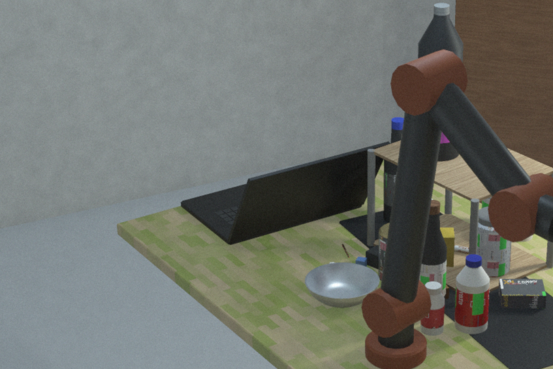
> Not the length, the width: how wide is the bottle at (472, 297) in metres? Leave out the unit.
0.06
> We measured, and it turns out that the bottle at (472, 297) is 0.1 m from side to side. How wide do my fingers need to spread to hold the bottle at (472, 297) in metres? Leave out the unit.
0.1
